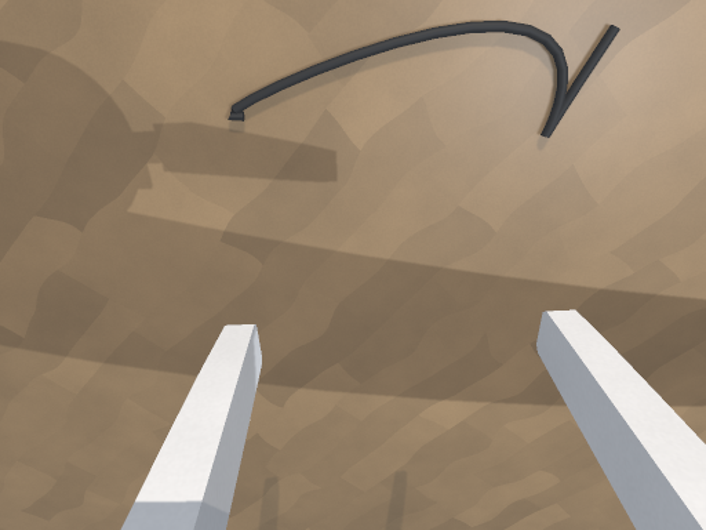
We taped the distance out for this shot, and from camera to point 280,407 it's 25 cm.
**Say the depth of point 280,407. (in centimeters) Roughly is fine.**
25 cm, as you mentioned.

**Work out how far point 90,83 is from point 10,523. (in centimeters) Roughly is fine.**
It comes to 31 cm.

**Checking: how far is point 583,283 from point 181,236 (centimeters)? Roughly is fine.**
I get 18 cm.

